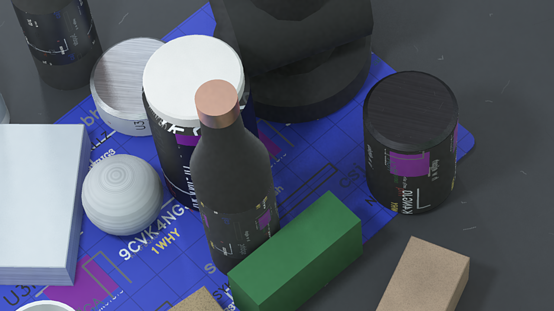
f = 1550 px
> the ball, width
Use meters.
0.065 metres.
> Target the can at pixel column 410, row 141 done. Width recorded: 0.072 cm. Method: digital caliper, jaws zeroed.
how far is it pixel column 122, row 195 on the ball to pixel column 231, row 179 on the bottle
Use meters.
0.141 metres.
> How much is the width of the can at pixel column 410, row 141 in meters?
0.072 cm can't be right. It looks like about 0.072 metres.
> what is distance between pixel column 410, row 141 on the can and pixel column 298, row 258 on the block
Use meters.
0.125 metres.
